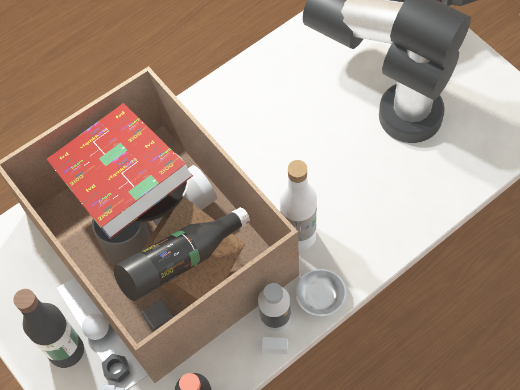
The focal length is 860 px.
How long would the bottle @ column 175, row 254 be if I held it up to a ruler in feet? Around 0.8 feet.
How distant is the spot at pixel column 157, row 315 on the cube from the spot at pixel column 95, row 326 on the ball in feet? Around 0.3 feet.
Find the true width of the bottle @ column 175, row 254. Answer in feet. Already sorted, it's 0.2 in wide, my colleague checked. Roughly 0.2 feet. The 0.2 in figure must have the wrong number or unit.
